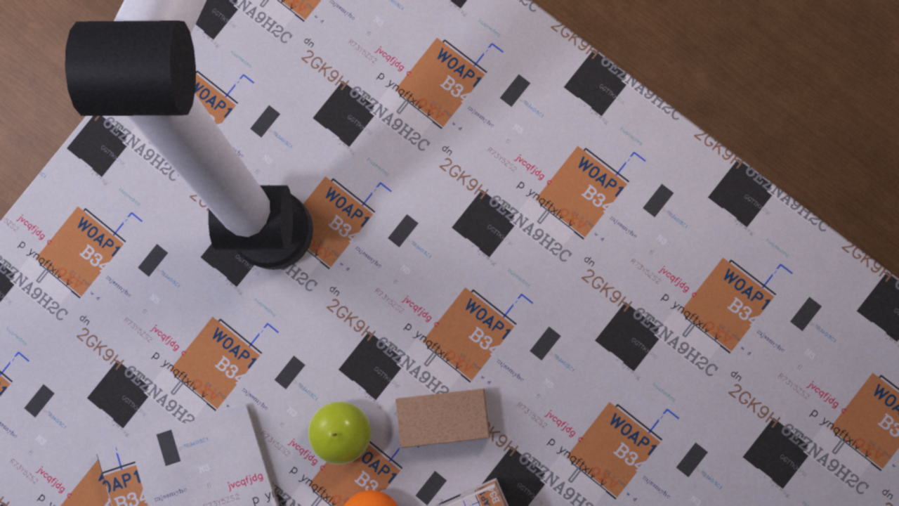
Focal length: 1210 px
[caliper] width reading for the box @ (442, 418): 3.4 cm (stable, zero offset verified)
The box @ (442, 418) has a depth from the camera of 85.7 cm.
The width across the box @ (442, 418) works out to 3.4 cm.
